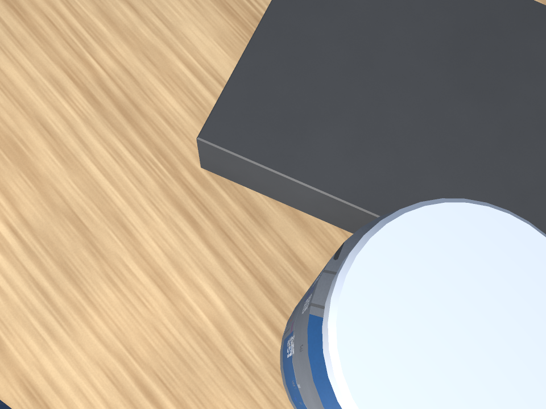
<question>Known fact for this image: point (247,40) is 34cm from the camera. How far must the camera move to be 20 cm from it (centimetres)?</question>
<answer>14 cm</answer>
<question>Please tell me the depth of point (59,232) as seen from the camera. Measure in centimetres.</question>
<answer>29.6 cm</answer>
